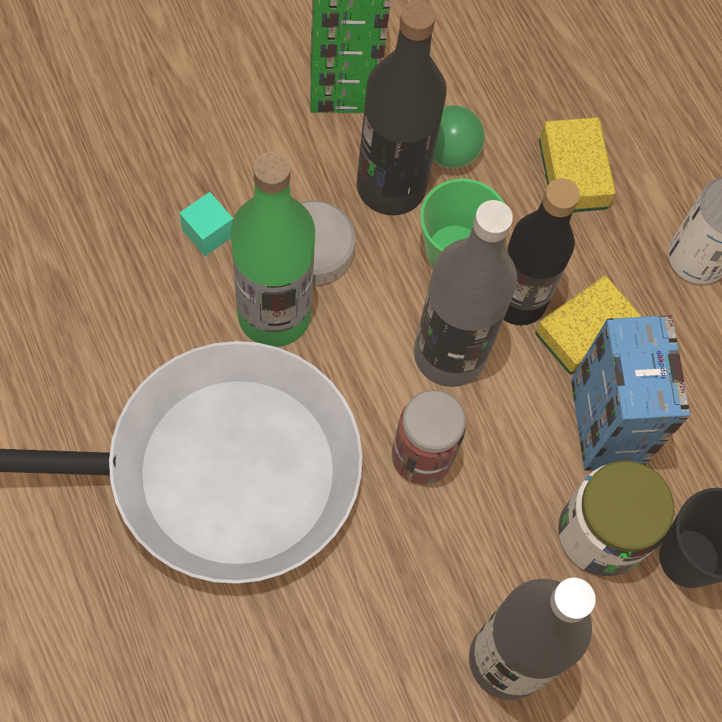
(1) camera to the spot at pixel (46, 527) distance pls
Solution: 125.2 cm
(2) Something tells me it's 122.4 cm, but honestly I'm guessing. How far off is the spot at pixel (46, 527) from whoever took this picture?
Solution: 125.2 cm
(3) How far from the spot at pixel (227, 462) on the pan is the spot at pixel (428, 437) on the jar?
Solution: 21.8 cm
